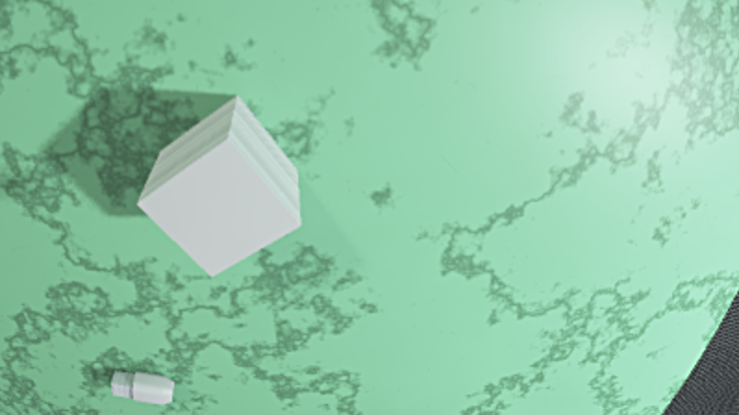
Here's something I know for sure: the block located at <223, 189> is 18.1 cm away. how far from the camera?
It's 18.1 cm.
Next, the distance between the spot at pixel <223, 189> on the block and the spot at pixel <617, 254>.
Straight line: 26.1 cm.
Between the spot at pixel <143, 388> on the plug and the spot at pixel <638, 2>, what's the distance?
I get 37.9 cm.
